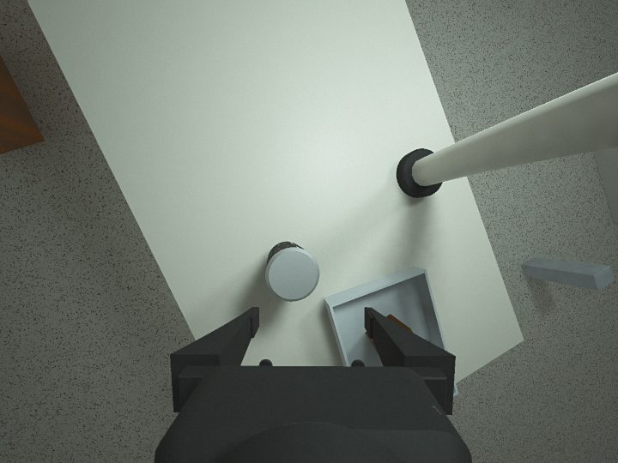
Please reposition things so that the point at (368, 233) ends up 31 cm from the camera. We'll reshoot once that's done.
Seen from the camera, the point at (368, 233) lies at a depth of 39.8 cm.
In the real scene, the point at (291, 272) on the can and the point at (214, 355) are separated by 16.9 cm, point to point.
